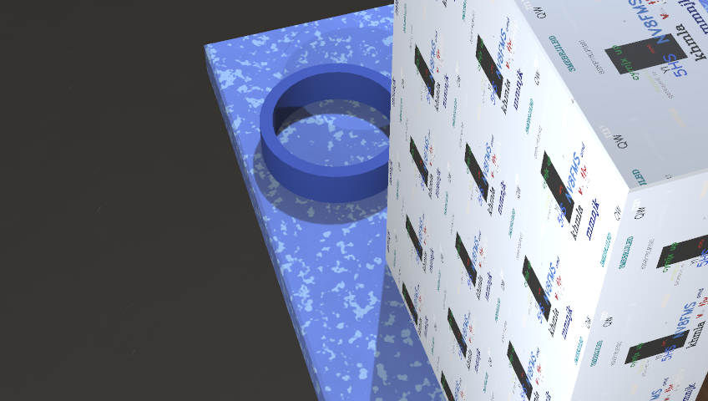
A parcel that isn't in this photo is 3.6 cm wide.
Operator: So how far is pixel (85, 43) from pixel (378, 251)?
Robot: 149.5 cm
